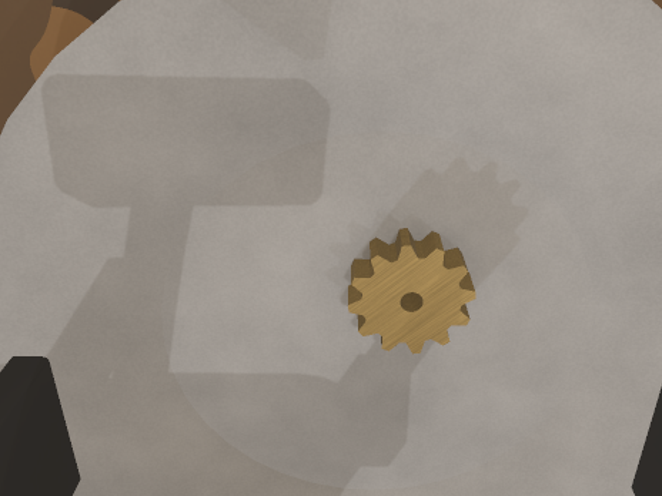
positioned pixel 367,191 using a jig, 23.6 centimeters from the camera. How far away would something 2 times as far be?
That comes to 47.2 centimeters.
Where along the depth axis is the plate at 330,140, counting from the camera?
22.7 centimeters.
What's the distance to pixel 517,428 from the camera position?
The depth is 28.7 centimeters.
